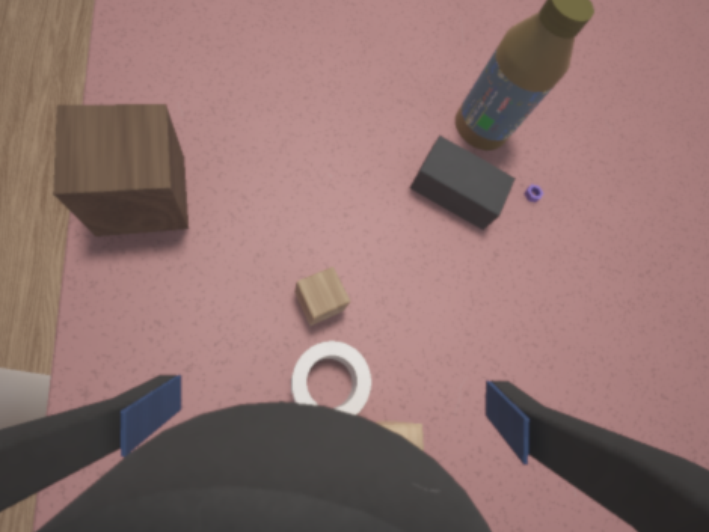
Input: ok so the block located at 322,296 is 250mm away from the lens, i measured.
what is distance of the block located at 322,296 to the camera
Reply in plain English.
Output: Depth: 250mm.
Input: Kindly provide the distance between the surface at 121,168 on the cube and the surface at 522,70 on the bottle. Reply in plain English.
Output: Straight line: 253mm.
